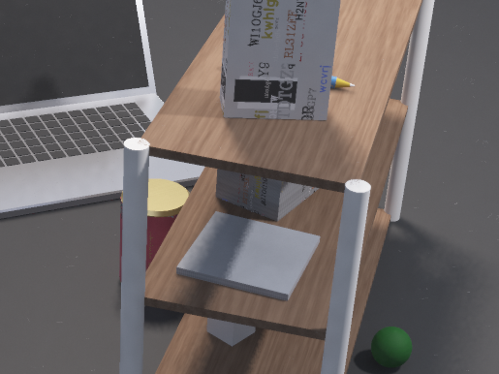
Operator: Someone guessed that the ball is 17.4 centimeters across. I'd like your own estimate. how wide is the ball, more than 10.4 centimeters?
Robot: no
